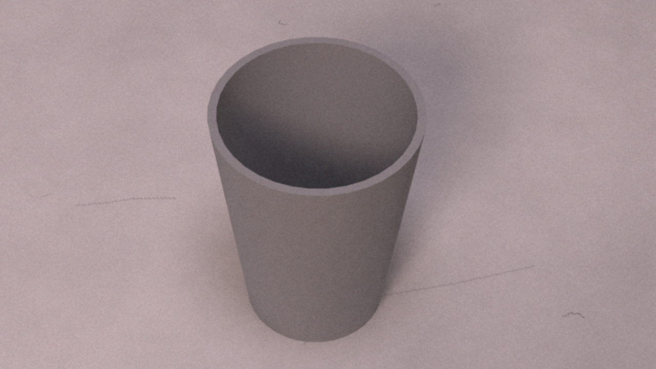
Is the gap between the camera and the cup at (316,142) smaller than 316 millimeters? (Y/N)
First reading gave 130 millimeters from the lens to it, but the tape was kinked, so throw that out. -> N.
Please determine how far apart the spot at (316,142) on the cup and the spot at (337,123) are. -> 13 millimeters.
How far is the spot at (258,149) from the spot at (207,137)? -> 84 millimeters.
